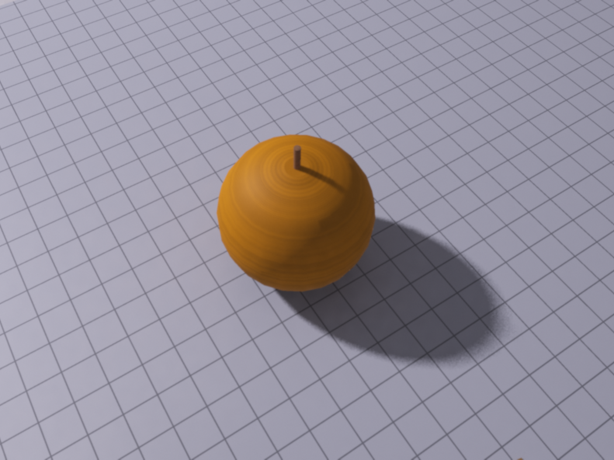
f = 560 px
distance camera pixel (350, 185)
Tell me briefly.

About 201 millimeters.

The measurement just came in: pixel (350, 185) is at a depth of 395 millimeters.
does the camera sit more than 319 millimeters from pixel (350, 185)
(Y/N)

Y

